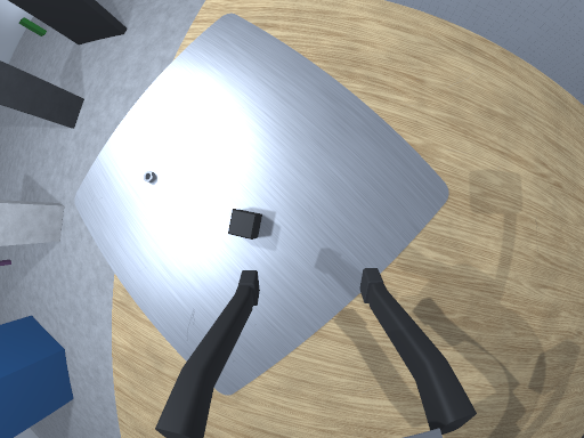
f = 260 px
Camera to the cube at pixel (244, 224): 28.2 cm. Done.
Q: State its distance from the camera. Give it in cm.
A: 28.2
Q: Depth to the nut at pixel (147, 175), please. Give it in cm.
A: 32.7
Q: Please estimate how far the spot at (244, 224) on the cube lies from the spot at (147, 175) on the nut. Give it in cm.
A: 17.5
